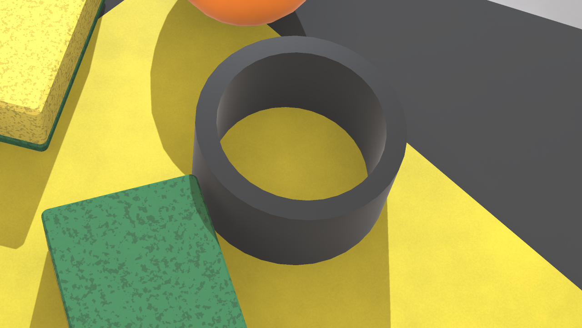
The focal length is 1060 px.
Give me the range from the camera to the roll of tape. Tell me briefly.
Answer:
About 20.3 inches from the camera.
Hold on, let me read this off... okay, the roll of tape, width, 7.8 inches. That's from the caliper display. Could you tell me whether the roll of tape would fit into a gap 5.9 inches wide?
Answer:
nope
